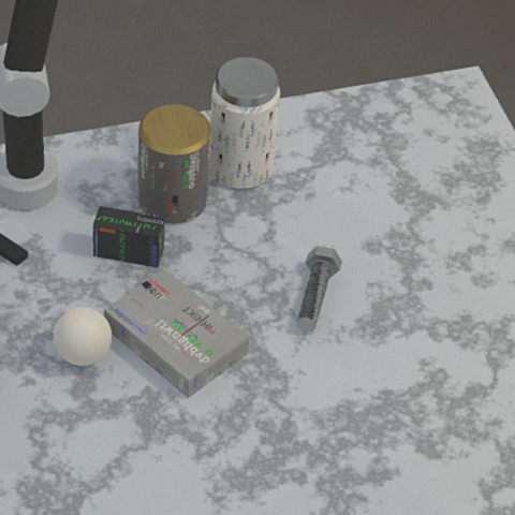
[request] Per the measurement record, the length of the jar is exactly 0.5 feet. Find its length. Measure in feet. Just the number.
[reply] 0.5
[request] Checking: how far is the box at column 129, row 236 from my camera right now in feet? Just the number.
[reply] 6.1
